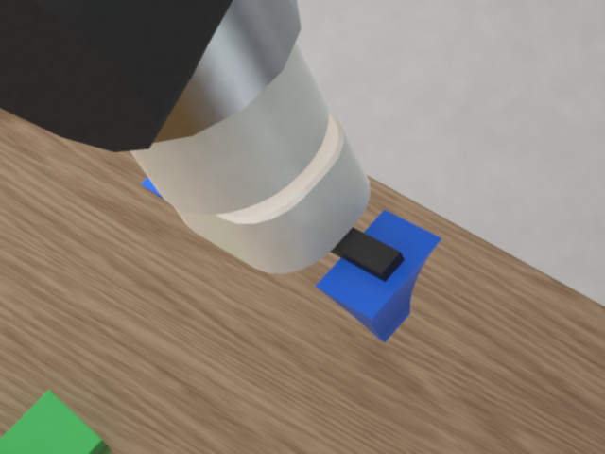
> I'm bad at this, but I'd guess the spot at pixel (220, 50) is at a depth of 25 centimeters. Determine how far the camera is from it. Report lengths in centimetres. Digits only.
39.6
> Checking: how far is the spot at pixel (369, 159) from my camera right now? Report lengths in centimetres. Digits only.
174.6
